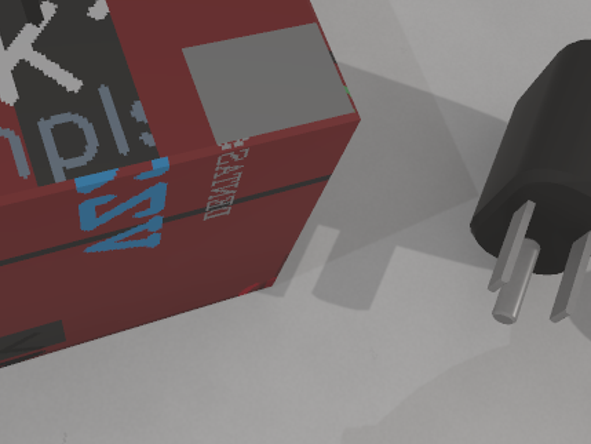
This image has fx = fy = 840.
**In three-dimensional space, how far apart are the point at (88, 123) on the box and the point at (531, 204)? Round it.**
Roughly 0.09 metres in a straight line.

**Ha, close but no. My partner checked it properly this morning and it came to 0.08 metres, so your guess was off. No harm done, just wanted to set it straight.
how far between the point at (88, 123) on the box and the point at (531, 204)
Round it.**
Straight line: 0.08 metres.

